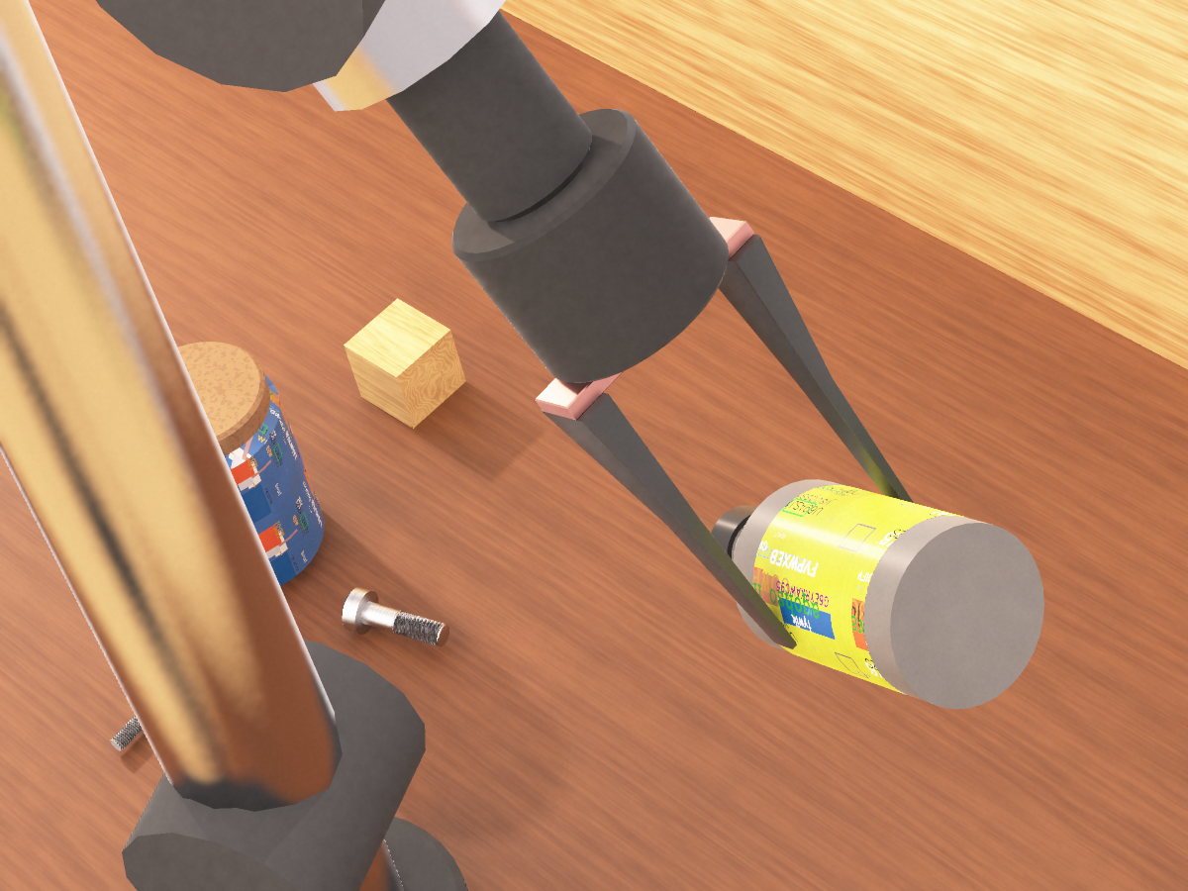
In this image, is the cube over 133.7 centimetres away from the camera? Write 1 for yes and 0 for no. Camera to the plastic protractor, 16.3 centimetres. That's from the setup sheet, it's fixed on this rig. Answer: 1
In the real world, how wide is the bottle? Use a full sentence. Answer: The physical width of the bottle comes out to 6 centimetres.
